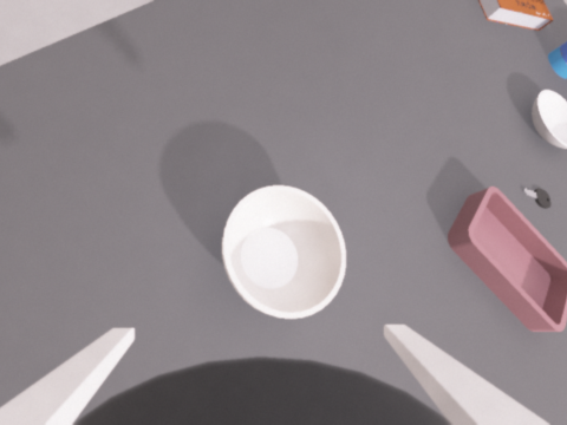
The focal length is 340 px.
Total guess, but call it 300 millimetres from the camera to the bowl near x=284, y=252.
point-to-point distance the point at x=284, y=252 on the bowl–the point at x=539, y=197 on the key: 317 millimetres
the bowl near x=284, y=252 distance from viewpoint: 235 millimetres
